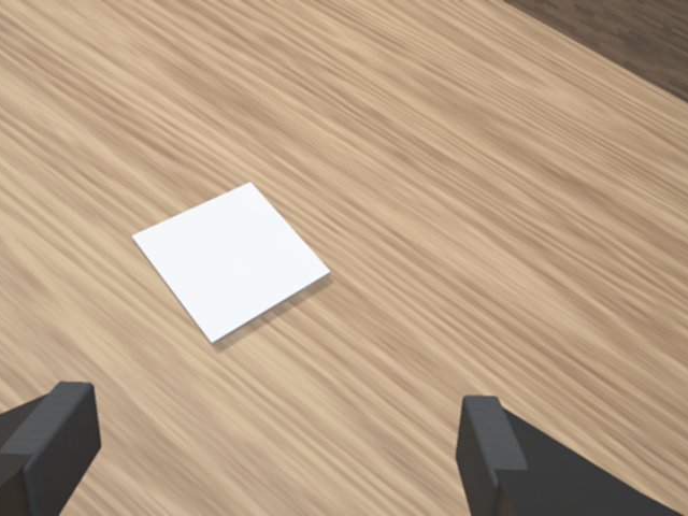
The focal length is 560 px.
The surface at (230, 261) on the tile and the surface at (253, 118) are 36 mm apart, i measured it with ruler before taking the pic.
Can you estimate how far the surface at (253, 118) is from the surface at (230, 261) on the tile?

36 mm

